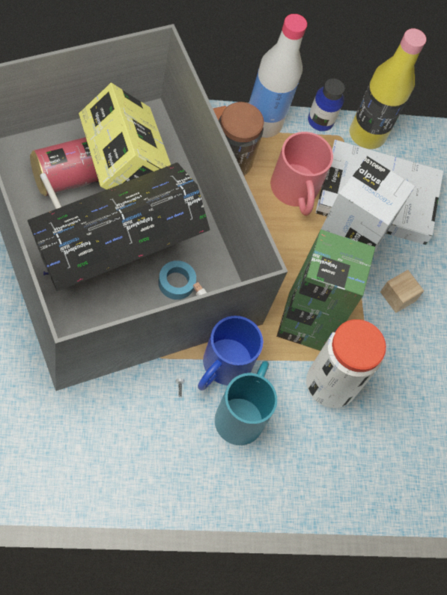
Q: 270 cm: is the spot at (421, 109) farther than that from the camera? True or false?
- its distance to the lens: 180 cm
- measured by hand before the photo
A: False
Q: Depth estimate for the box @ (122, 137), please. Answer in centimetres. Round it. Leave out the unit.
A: 97
